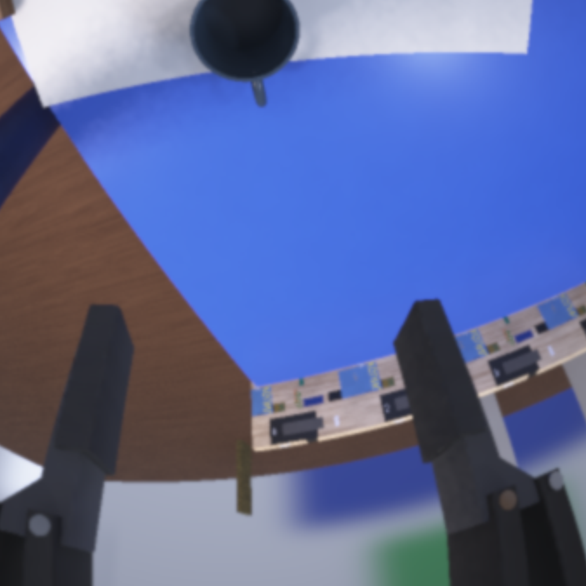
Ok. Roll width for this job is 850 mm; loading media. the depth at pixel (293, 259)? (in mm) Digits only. 533
